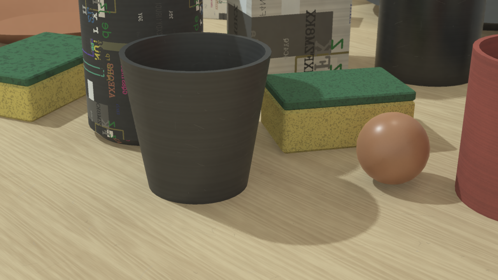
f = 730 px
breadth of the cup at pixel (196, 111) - 6.4 cm
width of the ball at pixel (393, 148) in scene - 3.9 cm
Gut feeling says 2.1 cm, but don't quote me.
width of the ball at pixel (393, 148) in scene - 3.9 cm
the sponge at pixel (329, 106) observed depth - 43.3 cm
